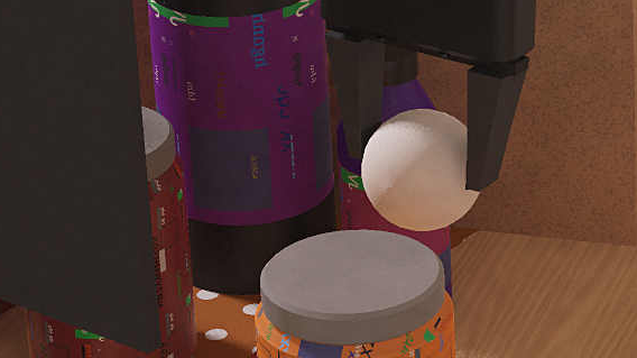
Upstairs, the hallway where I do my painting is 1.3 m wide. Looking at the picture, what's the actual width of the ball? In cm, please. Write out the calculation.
Distance from the camera ≈ 144.3 cm
Opposite edges: (364, 182), (466, 161)
Apparent span = √((466 − 364)² + (182 − 161)²) = 104 px
Focal length ≈ 3150 px
True span = distance from the camera × apparent span / focal length = 144.3 × 104 / 3150 = 4.8 cm
